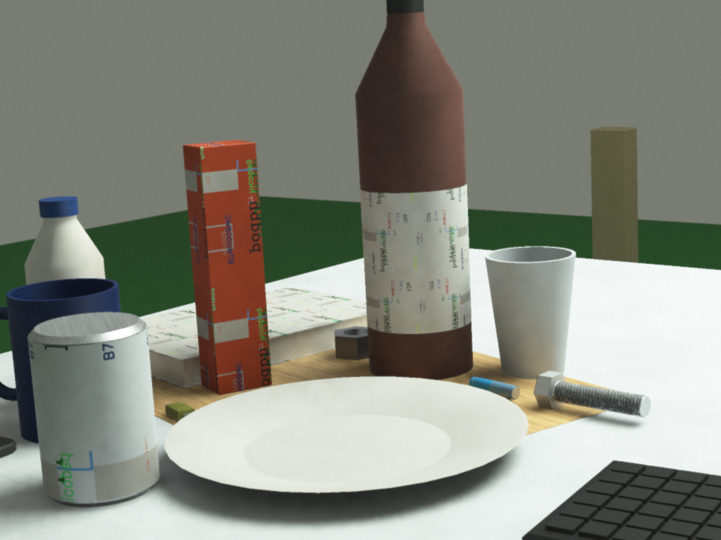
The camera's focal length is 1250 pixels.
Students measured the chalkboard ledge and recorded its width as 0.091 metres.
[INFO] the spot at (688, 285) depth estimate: 1.324 metres
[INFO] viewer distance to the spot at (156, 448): 0.806 metres
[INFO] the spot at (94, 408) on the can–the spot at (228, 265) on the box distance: 0.254 metres
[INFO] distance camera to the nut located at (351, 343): 1.093 metres
